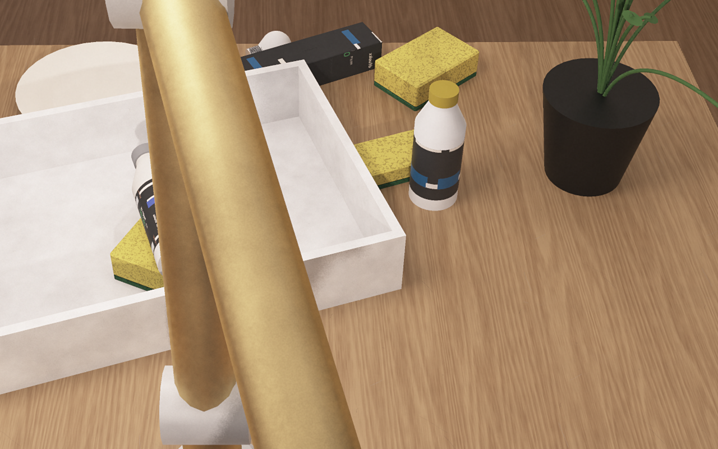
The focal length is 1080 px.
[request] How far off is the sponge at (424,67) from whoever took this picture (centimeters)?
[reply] Maybe 128.3 centimetres.
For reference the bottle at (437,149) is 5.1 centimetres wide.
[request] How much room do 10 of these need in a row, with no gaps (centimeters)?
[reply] That would be 51 centimetres.
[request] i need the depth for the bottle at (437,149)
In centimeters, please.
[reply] The depth is 109.2 centimetres.
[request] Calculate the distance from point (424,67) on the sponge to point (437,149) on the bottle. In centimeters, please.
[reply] 21.4 centimetres
